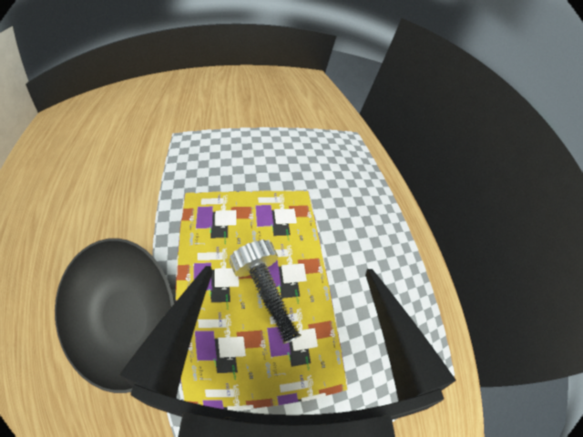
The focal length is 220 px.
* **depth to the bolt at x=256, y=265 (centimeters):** 16.3
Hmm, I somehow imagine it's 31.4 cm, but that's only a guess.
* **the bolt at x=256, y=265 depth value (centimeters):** 16.3
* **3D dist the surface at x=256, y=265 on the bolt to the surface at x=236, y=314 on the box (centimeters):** 4.7
